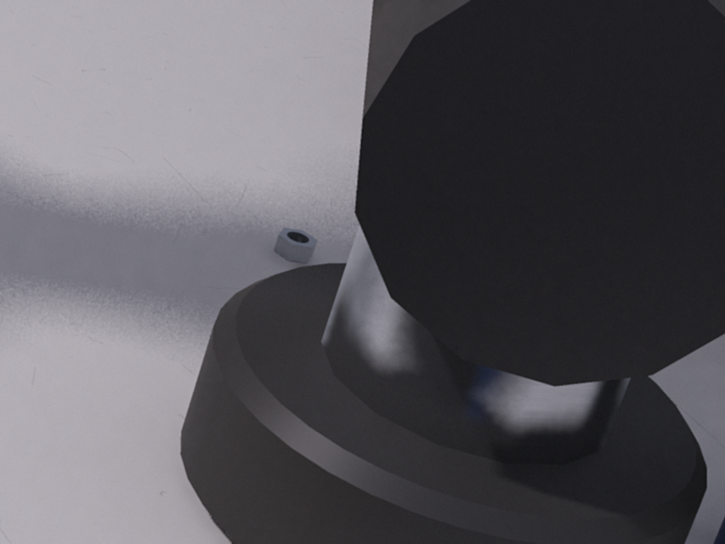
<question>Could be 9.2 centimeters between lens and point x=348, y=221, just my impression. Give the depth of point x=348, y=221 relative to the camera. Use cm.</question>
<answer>It's 70.1 cm away.</answer>
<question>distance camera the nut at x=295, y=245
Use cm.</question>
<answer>Around 66.4 cm.</answer>
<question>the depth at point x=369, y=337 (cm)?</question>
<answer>Close to 52.7 cm.</answer>
